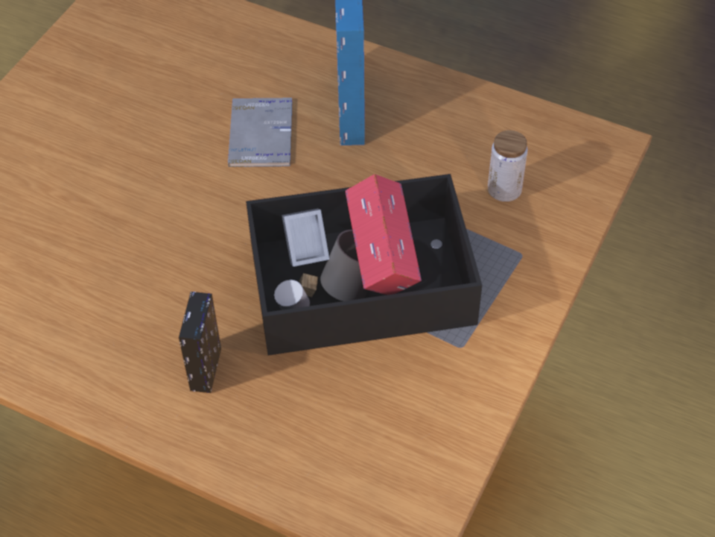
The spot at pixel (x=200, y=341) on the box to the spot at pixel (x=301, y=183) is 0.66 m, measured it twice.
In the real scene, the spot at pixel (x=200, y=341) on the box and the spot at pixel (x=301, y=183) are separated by 0.66 m, point to point.
